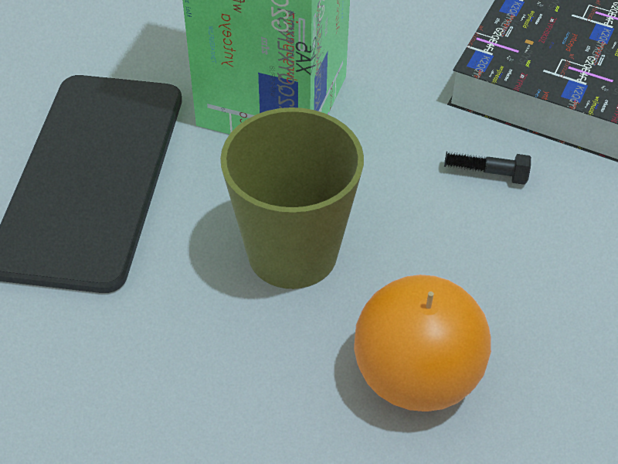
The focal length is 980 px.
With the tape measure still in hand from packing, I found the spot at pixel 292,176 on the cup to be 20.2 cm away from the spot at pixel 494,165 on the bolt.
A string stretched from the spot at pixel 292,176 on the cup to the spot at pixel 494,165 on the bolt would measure 20.2 cm.
